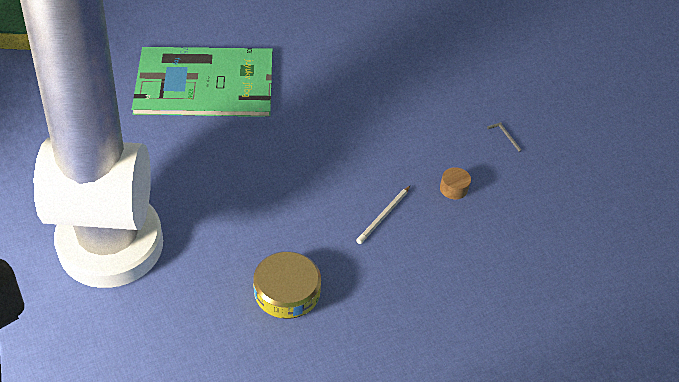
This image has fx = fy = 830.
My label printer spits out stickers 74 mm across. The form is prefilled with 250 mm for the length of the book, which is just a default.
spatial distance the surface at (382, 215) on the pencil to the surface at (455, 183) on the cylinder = 113 mm
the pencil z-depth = 1134 mm
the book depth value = 1283 mm
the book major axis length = 207 mm
